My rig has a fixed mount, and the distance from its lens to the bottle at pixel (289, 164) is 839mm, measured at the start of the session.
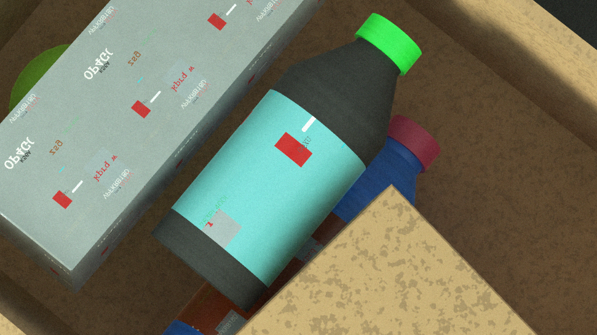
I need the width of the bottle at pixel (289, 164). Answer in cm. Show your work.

Distance from the camera ≈ 83.9 cm (from the question)
Edge pixels: (251, 112), (347, 191)
Size in pixels = sqrt((347 - 251)^2 + (191 - 112)^2) = 124 px
Focal length ≈ 1840 px
Real size = distance from the camera * size in pixels / focal length = 83.9 * 124 / 1840 = 5.7 cm
